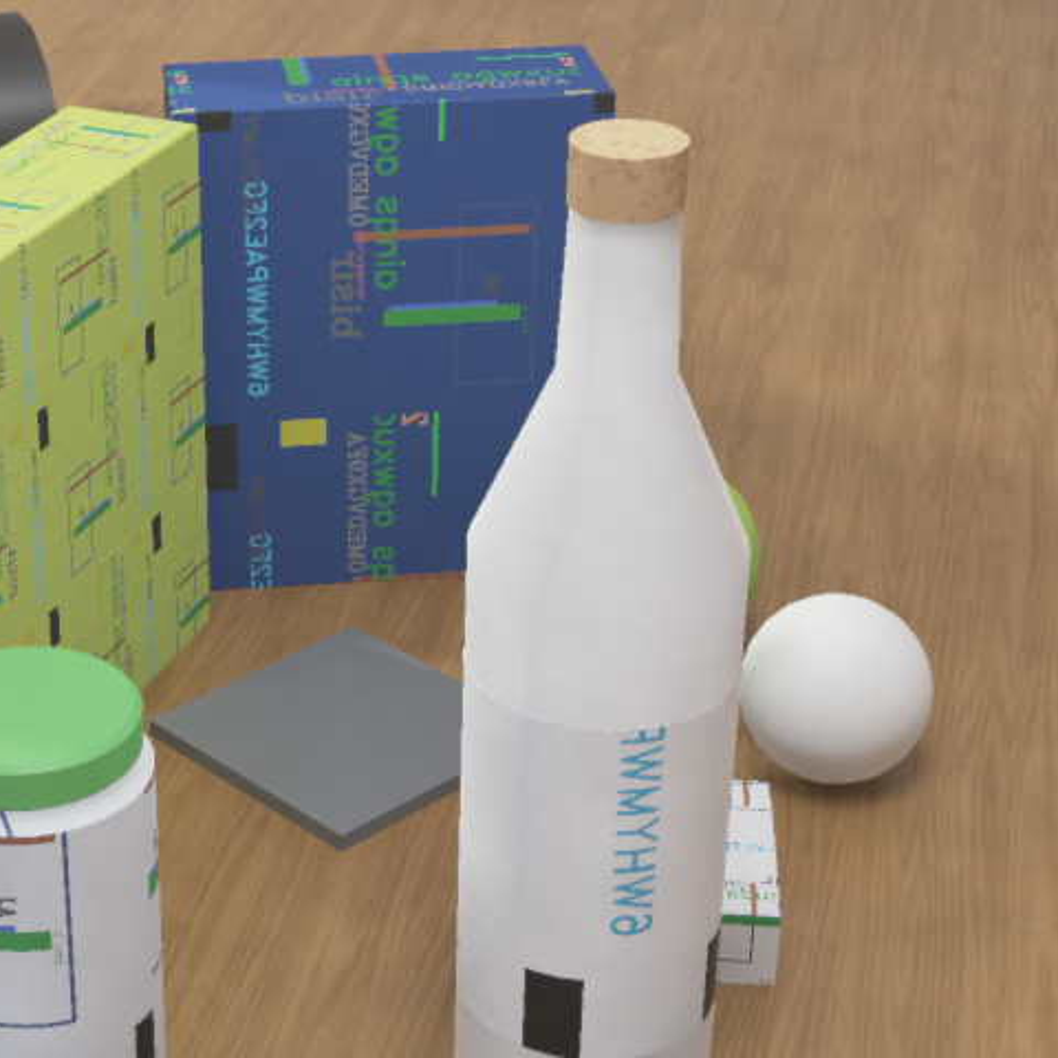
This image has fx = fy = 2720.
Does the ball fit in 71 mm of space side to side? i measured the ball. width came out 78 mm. nope
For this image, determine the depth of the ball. 1108 mm
